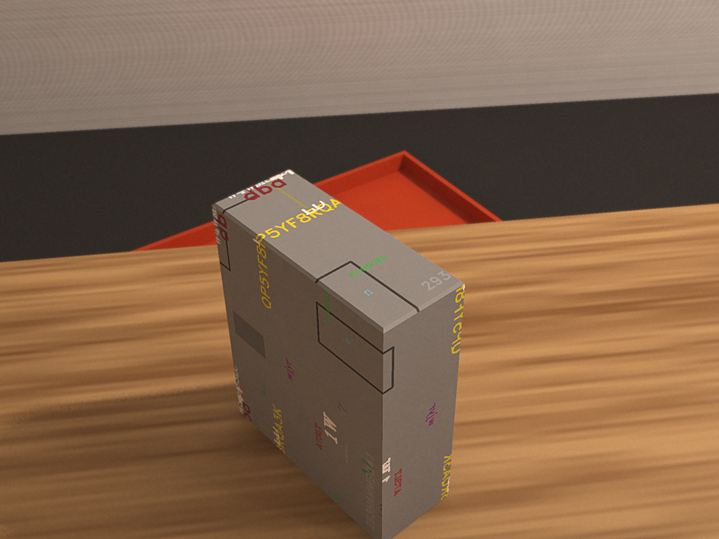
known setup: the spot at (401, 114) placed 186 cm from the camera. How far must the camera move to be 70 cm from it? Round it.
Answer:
It works out to 116 cm.
